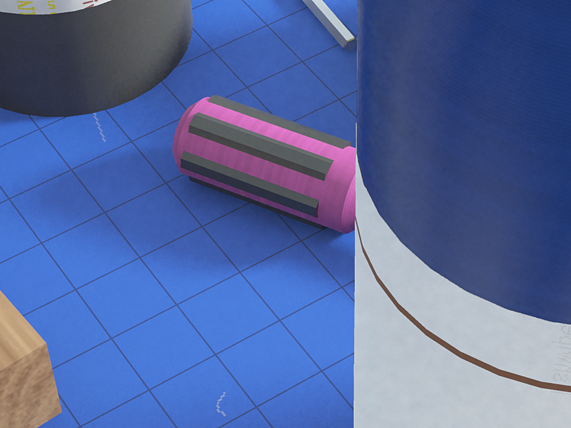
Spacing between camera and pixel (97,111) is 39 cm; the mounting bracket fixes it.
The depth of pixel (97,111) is 39 cm.
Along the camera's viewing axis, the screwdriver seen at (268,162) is 35 cm out.
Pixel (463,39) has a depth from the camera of 17 cm.
